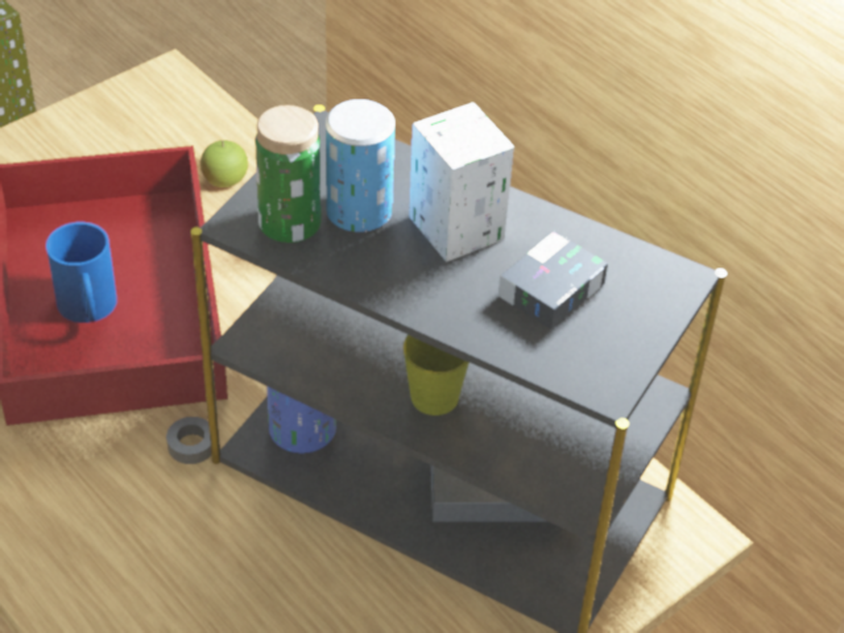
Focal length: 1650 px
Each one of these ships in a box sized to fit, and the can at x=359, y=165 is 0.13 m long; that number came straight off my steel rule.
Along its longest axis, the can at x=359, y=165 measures 0.13 m.
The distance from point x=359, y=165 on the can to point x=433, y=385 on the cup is 0.24 m.
